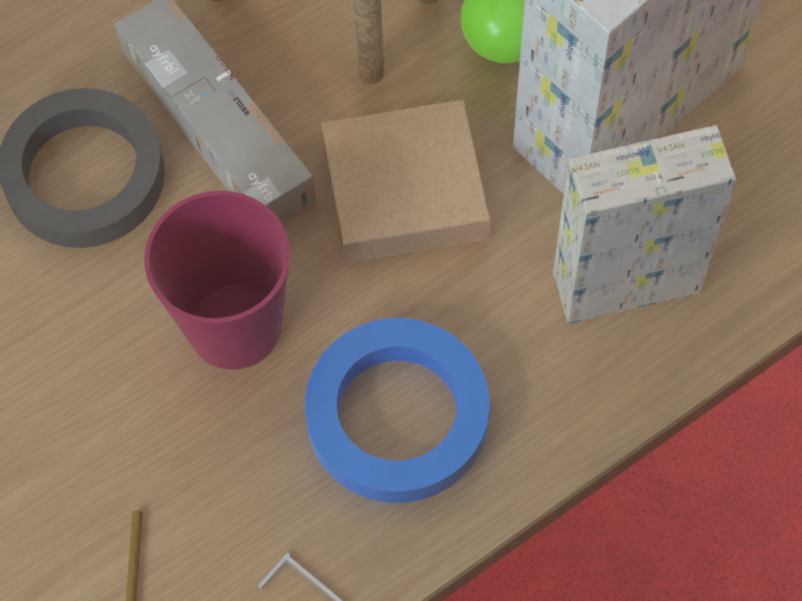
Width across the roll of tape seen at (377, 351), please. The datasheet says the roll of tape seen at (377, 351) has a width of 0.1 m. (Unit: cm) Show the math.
Real size = 10.0 cm, as given
Answer: 10.0 cm
